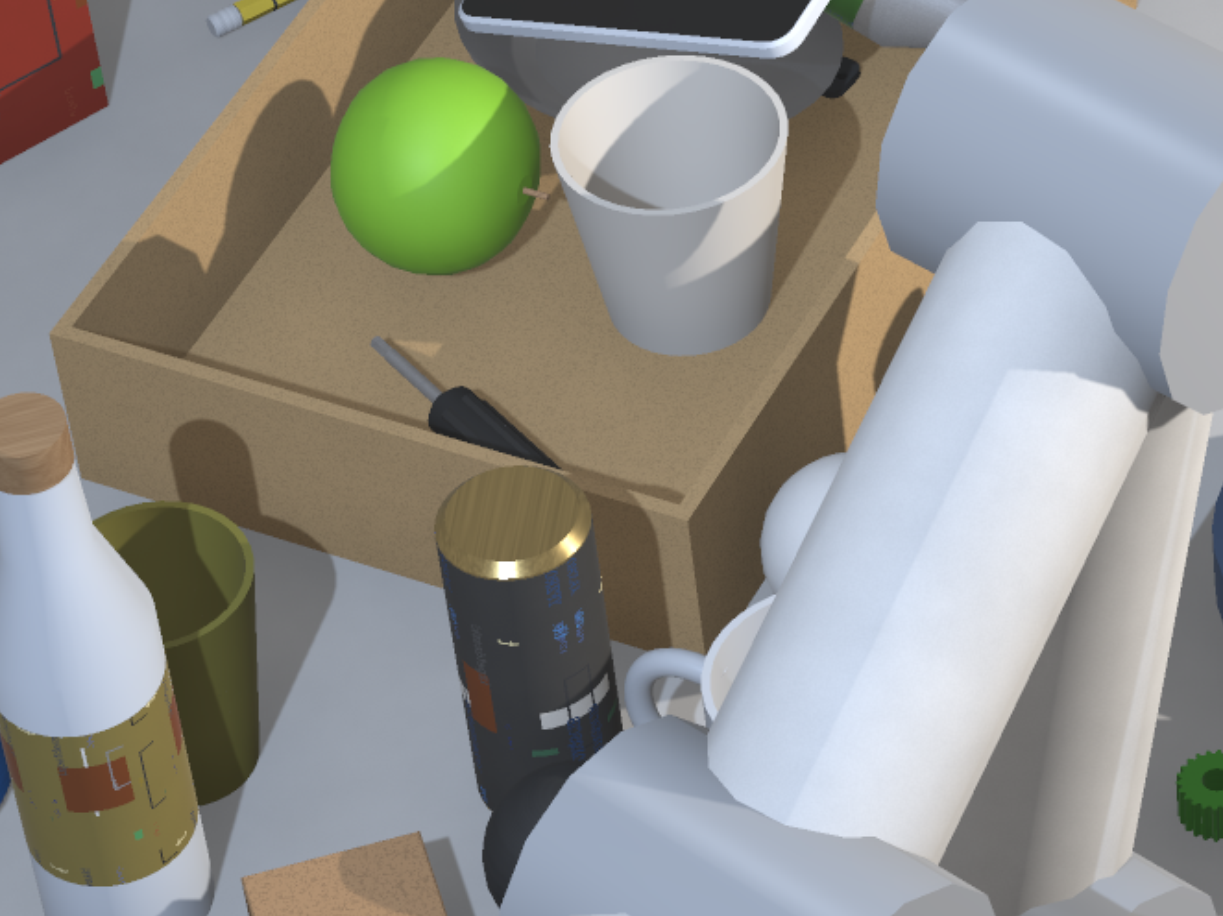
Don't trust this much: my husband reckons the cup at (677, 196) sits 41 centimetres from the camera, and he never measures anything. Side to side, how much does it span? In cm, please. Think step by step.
Depth ≈ 226.4 cm
Endpoints: (565, 193), (778, 215)
Apparent size = √((778 - 565)² + (215 - 193)²) = 214 px
Focal length ≈ 6200 px
True size = depth · apparent size / focal length = 226.4 · 214 / 6200 = 7.8 cm
